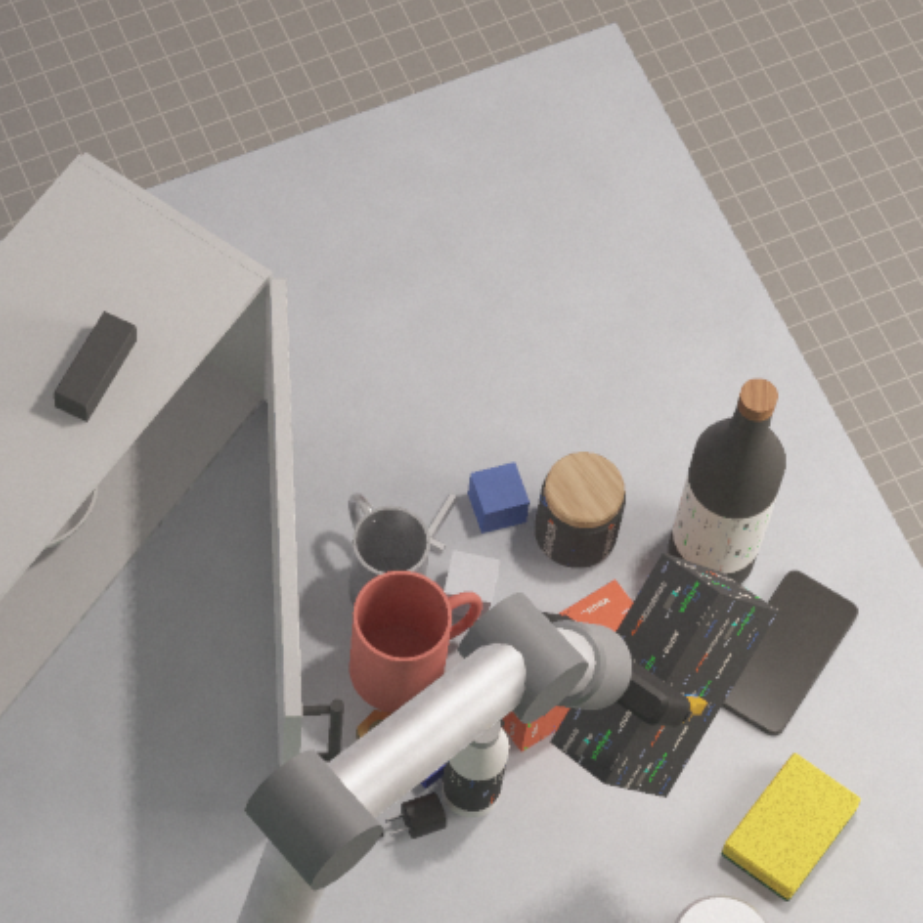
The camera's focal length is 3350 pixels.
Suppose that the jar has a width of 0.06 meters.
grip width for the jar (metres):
0.06
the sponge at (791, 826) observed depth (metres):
2.4
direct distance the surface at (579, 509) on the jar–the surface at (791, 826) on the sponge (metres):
0.27
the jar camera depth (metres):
2.45
